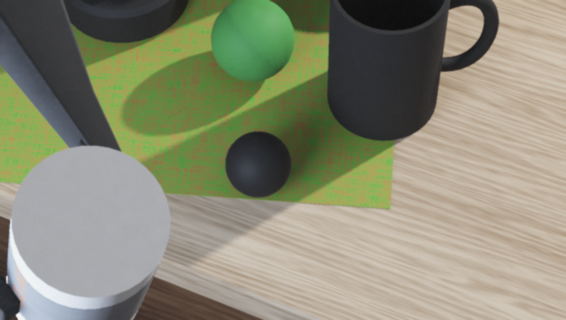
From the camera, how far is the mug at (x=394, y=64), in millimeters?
903
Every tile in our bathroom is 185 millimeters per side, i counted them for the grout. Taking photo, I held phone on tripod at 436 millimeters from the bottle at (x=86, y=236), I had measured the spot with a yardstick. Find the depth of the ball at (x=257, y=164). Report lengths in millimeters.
916
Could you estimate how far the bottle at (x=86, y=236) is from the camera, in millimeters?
436
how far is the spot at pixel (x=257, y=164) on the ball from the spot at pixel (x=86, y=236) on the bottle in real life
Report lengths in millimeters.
482
